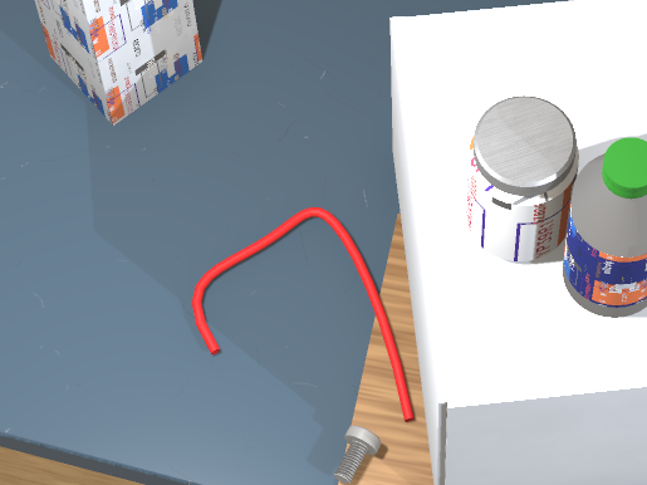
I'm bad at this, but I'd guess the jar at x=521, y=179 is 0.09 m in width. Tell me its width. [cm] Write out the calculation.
Distance ~ 134.3 cm
Edge pixels: (467, 175), (574, 181)
Apparent size = sqrt((574 - 467)**2 + (181 - 175)**2) = 107 px
Focal length ~ 2430 px
Actual size = distance * apparent size / focal length = 134.3 * 107 / 2430 = 5.9 cm
